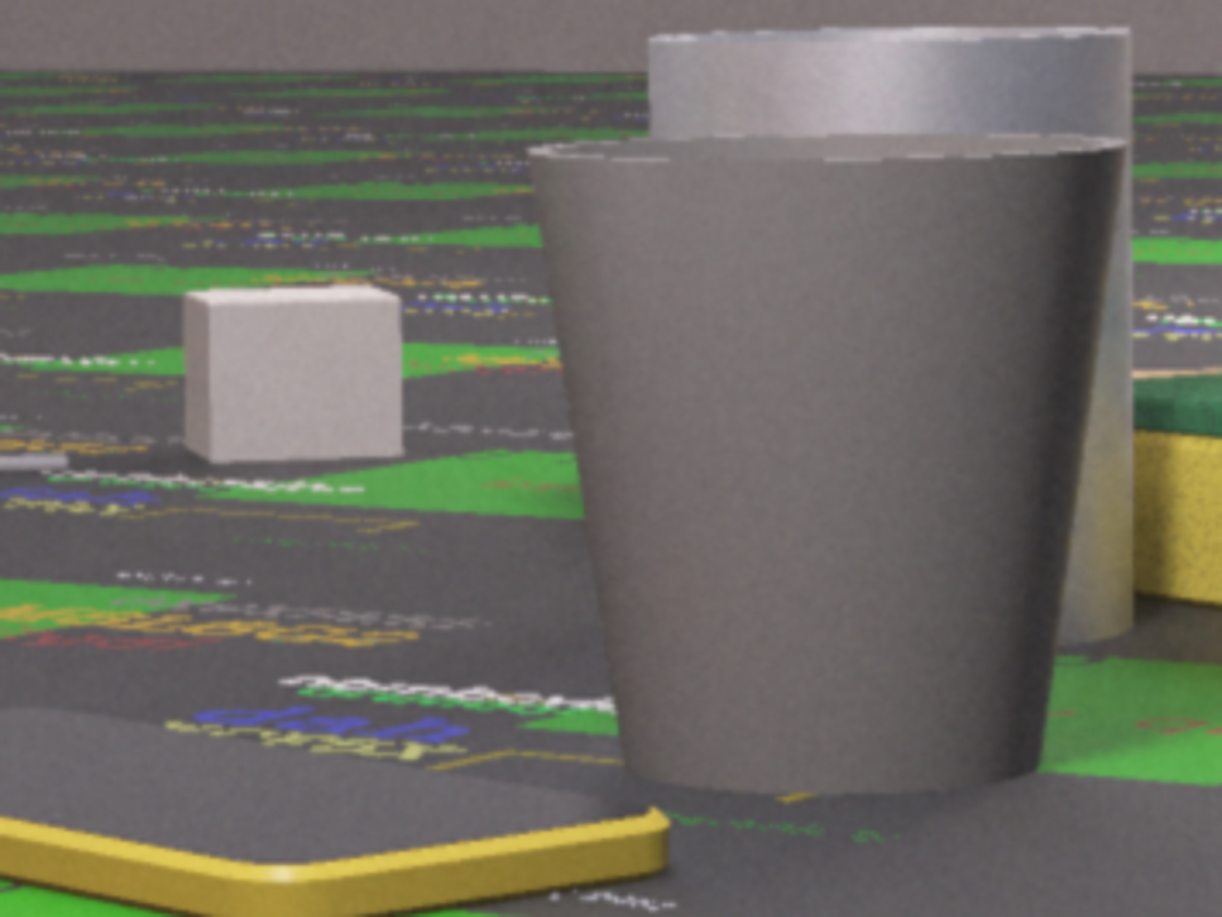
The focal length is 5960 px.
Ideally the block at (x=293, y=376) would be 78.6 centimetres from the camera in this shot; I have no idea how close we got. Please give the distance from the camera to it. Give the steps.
Actual span ≈ 4.7 cm
Endpoints: (188, 378), (401, 372)
Span in pixels = √((401 - 188)² + (378 - 372)²) = 213 px
Distance = focal length · actual span / span in pixels = 5960 · 4.7 / 213 = 131.5 cm
